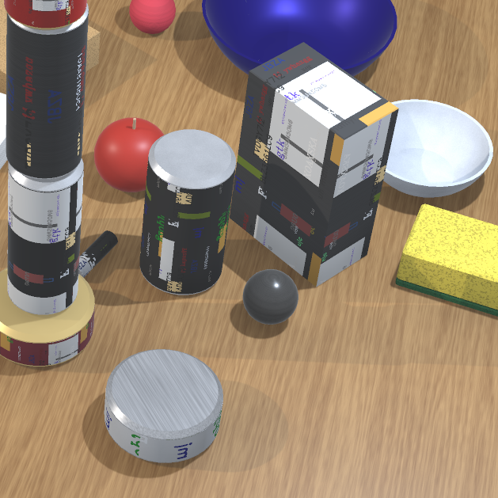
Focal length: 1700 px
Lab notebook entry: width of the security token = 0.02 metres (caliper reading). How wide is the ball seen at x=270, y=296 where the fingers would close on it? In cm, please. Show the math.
Depth ≈ 129.8 cm
Endpoints: (243, 296), (298, 296)
Apparent size = 298 − 243 = 55 px
Real size = depth × apparent size / focal length = 129.8 × 55 / 1700 = 4.2 cm
